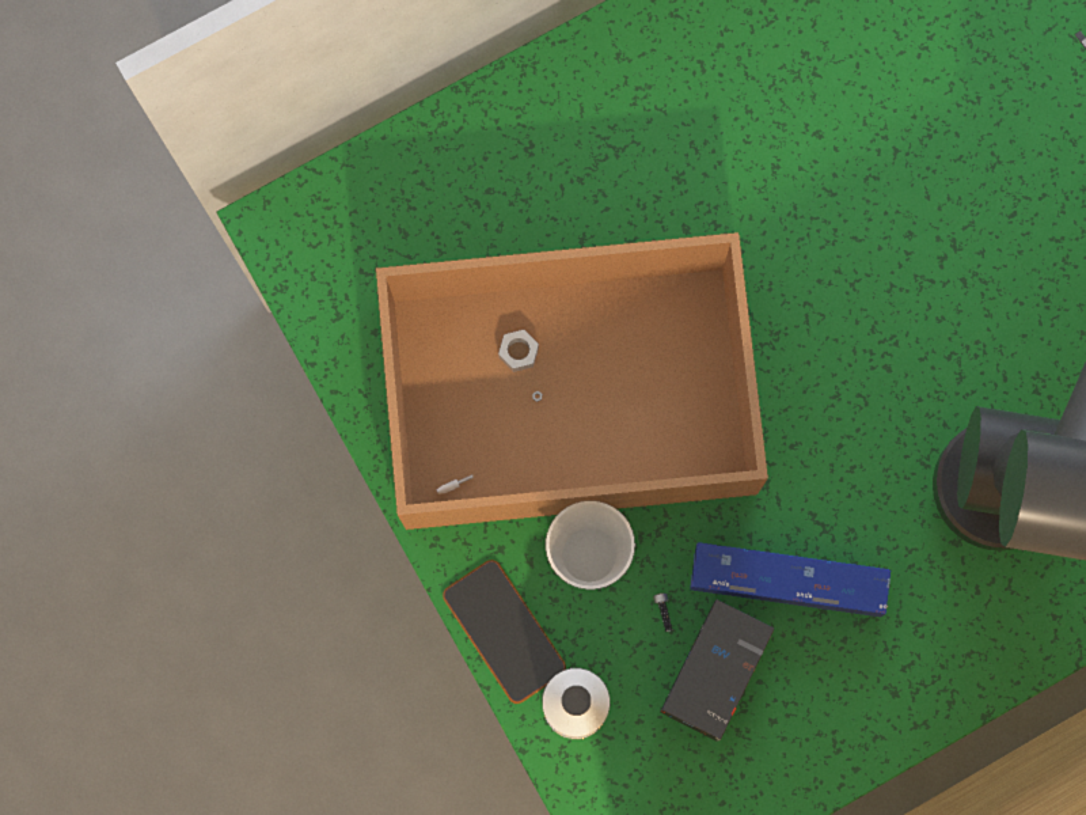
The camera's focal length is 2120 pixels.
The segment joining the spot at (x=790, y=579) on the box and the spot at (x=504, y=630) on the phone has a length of 31 centimeters.
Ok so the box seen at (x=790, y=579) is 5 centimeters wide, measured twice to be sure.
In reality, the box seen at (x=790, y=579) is 5 centimeters wide.
